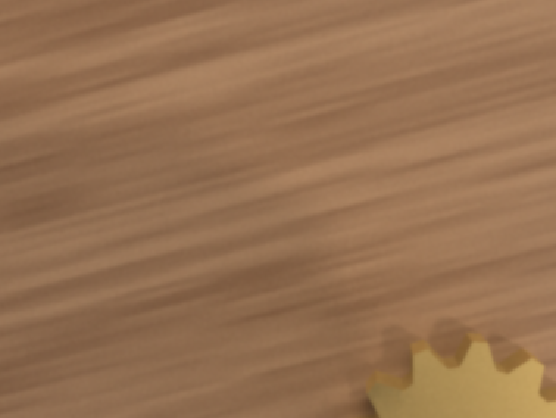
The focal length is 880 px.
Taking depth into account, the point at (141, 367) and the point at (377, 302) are 4.7cm apart.
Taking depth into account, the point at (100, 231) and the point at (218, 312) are 2.7cm apart.
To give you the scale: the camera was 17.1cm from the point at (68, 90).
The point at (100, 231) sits 17.2cm from the camera.
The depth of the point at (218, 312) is 17cm.
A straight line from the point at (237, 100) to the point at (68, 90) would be 3.2cm long.
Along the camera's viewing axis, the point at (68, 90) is 17.1cm out.
